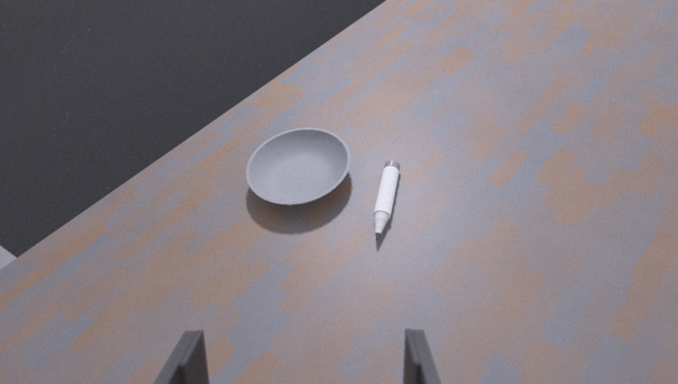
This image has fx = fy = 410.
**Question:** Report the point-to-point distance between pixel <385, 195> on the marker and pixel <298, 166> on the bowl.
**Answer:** 4in.

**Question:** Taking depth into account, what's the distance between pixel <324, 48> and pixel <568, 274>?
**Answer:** 16.3in.

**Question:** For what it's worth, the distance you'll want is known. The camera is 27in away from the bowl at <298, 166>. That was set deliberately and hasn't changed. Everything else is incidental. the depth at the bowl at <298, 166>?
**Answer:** 27in.

